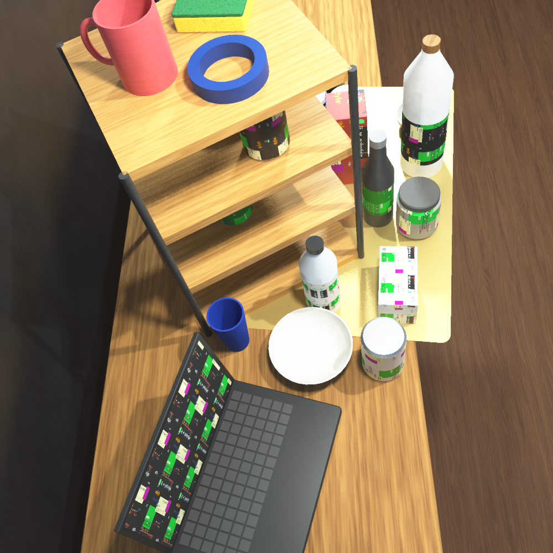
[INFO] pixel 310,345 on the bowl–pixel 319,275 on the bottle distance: 16 cm.
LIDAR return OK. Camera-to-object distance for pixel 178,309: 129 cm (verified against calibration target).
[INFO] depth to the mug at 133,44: 83 cm.
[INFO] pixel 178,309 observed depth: 129 cm.
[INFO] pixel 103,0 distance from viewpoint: 85 cm.
